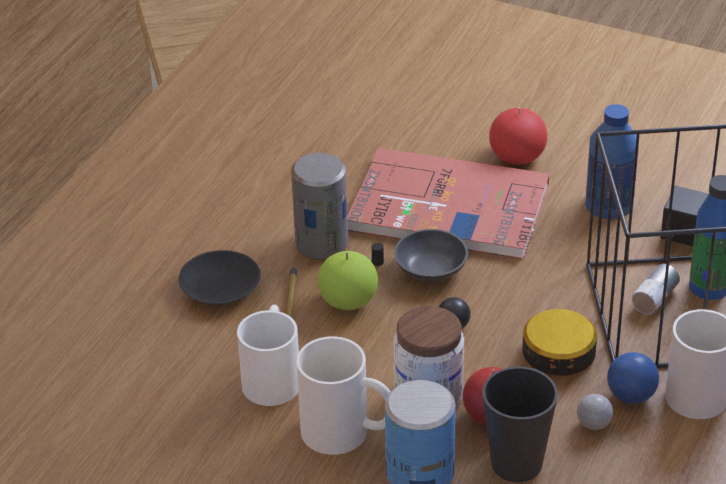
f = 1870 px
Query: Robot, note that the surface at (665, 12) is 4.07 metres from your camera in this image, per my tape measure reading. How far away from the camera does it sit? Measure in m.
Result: 4.07 metres
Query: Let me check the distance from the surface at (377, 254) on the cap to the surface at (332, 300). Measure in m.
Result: approximately 0.11 metres
